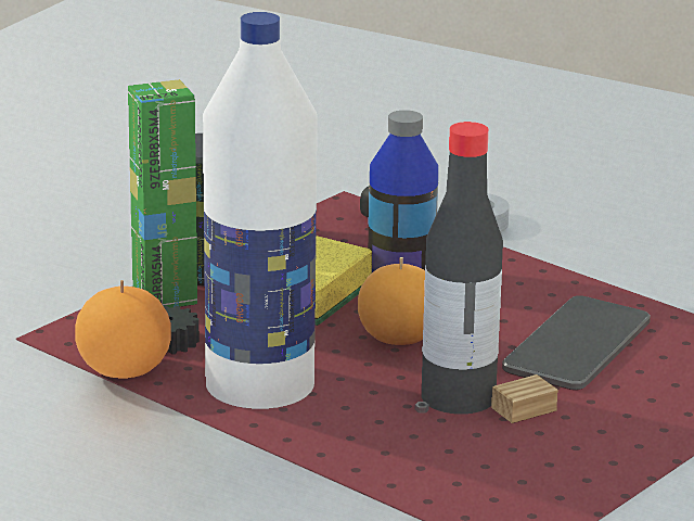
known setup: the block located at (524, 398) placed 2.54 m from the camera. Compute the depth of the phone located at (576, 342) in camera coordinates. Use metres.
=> 2.7 m.
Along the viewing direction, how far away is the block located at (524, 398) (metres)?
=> 2.54 m.
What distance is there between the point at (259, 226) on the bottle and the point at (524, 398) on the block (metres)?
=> 0.34 m.
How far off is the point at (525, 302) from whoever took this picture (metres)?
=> 2.82 m.
